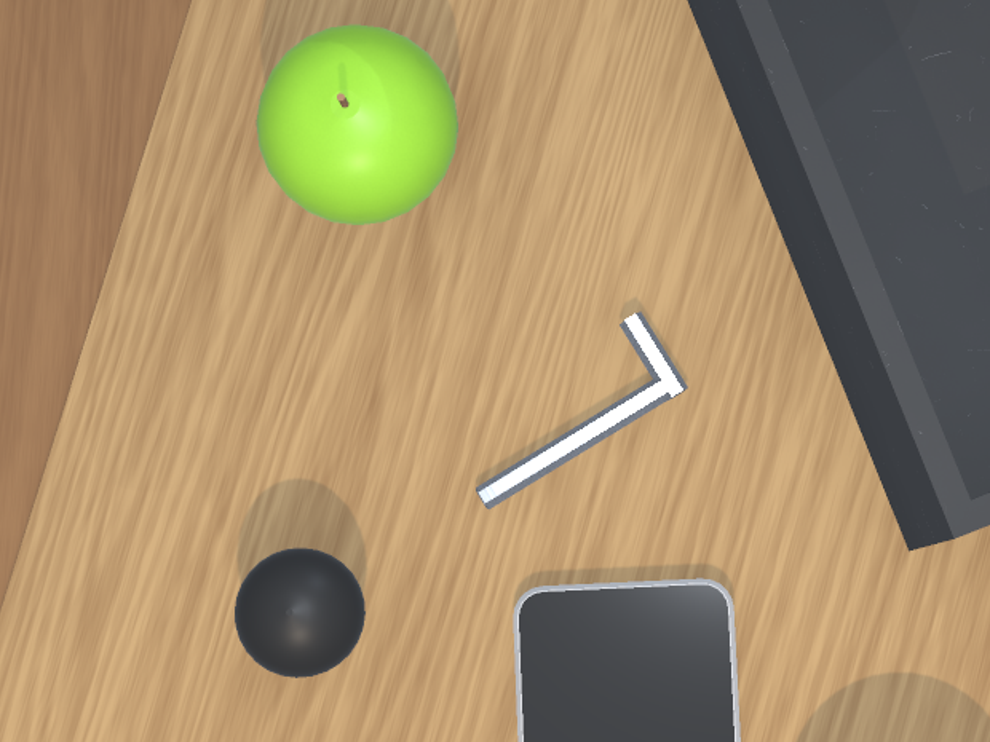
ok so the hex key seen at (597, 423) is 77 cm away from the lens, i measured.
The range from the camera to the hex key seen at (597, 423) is 77 cm.
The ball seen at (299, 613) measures 4 cm across.
